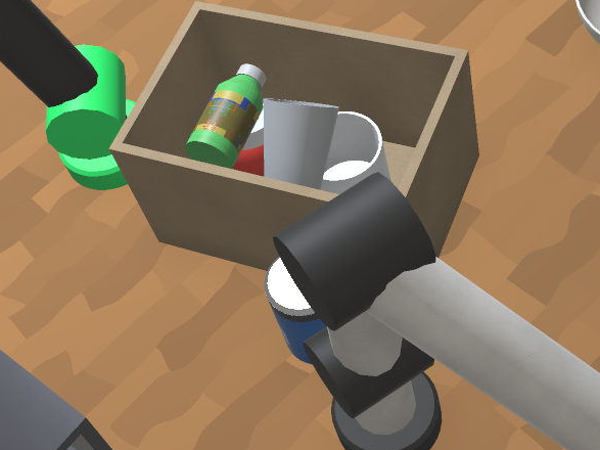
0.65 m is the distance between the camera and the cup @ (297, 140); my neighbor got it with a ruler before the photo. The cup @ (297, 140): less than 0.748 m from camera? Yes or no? yes
